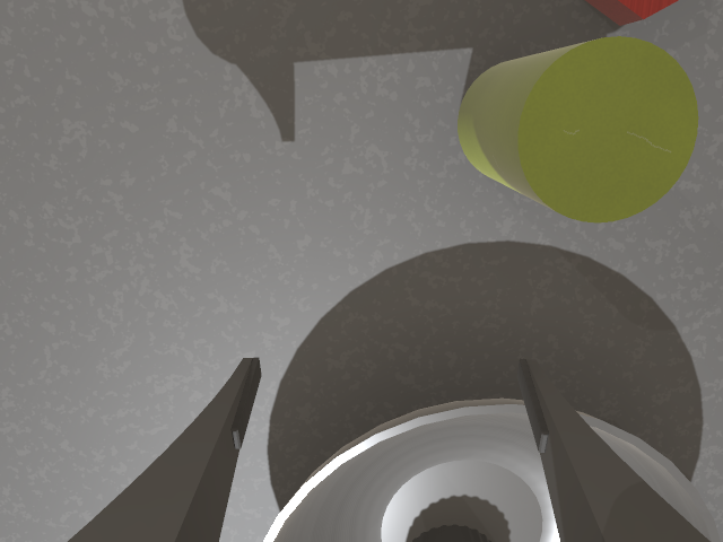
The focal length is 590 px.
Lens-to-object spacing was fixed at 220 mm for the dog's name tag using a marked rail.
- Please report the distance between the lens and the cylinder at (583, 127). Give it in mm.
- ~137 mm.
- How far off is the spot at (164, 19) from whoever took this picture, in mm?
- ~197 mm.
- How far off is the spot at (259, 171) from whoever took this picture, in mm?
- ~212 mm.
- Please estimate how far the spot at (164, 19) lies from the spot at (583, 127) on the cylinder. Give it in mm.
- ~141 mm.
